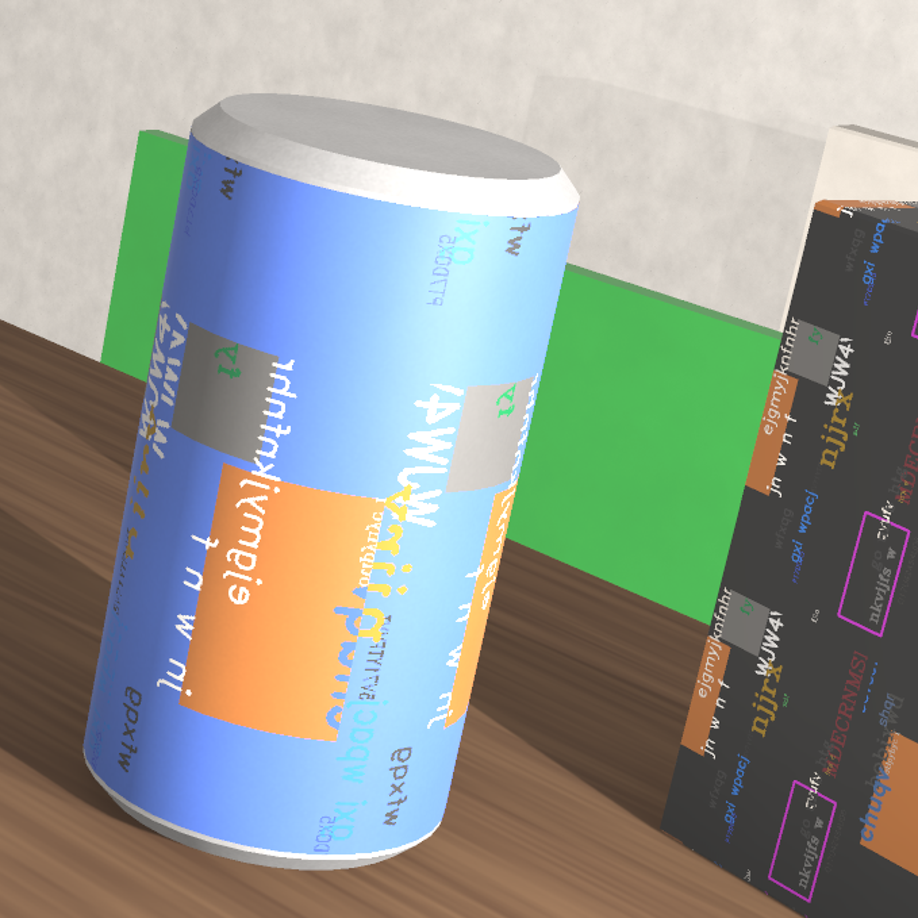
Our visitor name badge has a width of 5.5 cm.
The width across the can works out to 6.4 cm.
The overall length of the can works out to 13.2 cm.
